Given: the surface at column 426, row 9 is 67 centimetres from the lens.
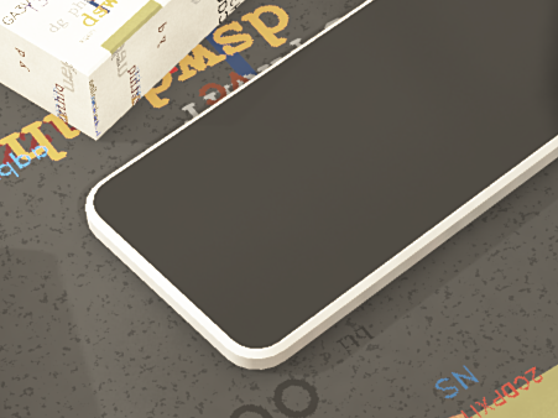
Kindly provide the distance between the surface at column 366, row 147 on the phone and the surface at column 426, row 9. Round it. 5 centimetres.
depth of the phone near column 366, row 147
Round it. 64 centimetres.
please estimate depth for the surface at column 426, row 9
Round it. 67 centimetres.
